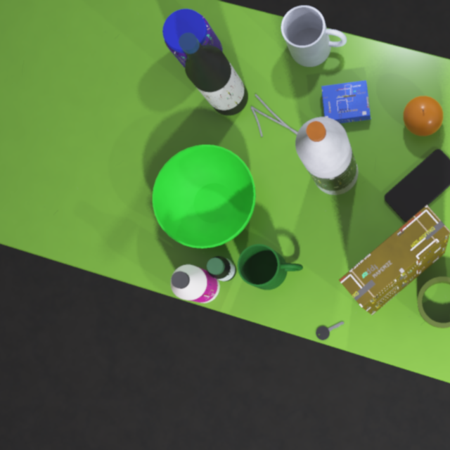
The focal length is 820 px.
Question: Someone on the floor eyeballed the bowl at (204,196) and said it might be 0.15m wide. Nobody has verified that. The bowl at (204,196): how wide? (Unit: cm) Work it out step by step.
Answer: Distance from the camera ≈ 155.5 cm
Edge pixels: (152, 196), (255, 196)
Size in the image = 255 - 152 = 103 px
Real size = distance from the camera · size in the image / focal length = 155.5 · 103 / 820 = 19.5 cm
